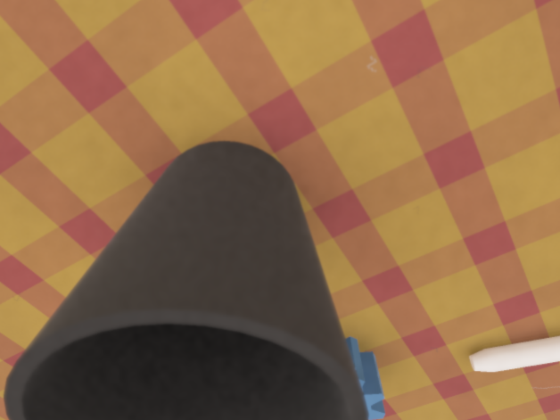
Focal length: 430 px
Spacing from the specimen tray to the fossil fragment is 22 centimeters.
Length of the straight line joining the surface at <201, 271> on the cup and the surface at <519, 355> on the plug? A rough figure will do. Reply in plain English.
The straight-line distance between the surface at <201, 271> on the cup and the surface at <519, 355> on the plug is 16 centimeters.
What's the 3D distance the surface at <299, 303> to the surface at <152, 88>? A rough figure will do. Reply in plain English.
The surface at <299, 303> and the surface at <152, 88> are 8 centimeters apart.
